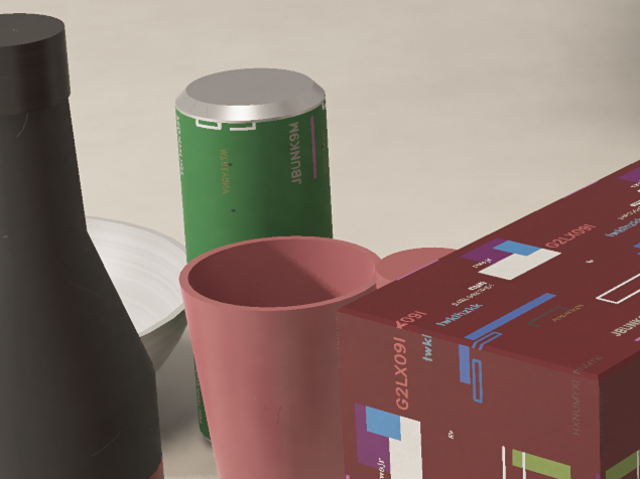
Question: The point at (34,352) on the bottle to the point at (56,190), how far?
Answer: Just about 40 millimetres.

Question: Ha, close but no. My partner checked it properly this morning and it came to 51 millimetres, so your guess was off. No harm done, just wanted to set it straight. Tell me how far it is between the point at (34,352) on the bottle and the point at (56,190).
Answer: 51 millimetres

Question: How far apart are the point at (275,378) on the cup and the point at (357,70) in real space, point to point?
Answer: Straight line: 721 millimetres.

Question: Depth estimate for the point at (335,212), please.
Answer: The depth is 1490 millimetres.

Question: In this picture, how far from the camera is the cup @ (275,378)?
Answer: 1060 millimetres from the camera.

